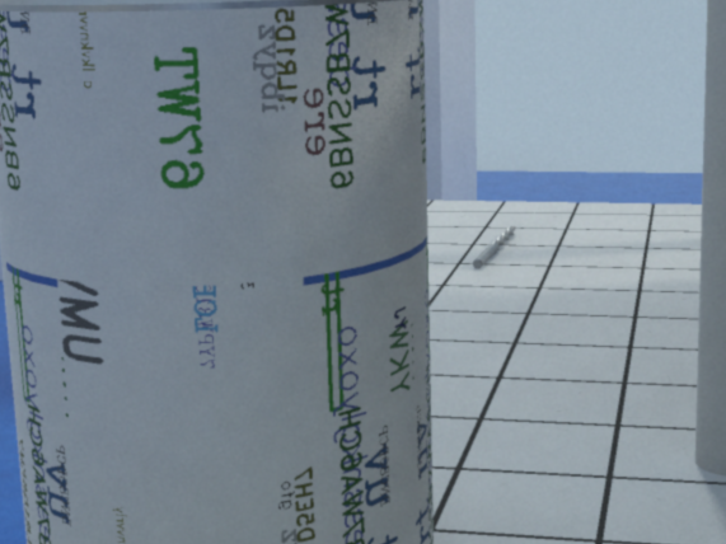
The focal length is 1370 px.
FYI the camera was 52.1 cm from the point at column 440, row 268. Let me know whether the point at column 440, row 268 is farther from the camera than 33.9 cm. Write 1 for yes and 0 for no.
1
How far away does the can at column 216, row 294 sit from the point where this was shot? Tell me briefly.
That's 21.9 cm.
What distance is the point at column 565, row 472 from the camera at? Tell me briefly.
It's 31.7 cm away.
